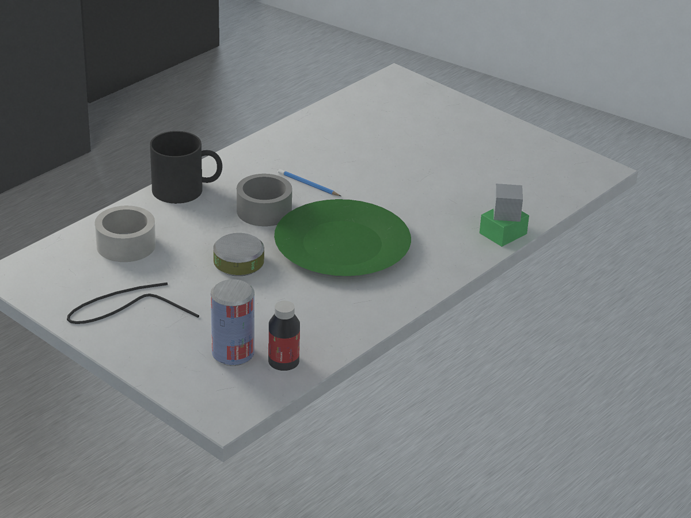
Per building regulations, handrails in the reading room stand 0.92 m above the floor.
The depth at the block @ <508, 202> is 2.63 m.
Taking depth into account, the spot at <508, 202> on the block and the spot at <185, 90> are 2.54 m apart.
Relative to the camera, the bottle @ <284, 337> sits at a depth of 2.33 m.
